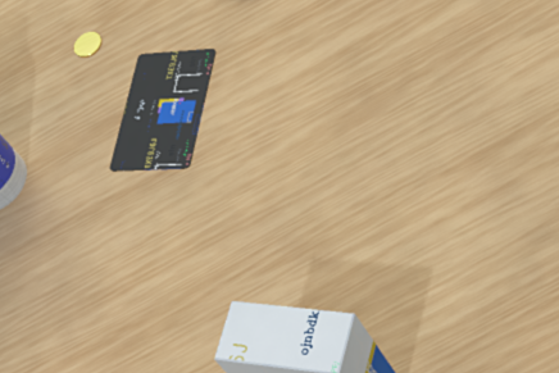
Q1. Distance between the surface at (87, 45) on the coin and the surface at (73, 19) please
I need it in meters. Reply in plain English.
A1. The 3D distance between the surface at (87, 45) on the coin and the surface at (73, 19) comes to 0.03 meters.

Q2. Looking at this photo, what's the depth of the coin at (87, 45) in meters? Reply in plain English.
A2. In camera coordinates, the coin at (87, 45) has a depth of 0.966 meters.

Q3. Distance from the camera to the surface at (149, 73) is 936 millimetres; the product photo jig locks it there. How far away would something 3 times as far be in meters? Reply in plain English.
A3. It works out to 2.808 meters.

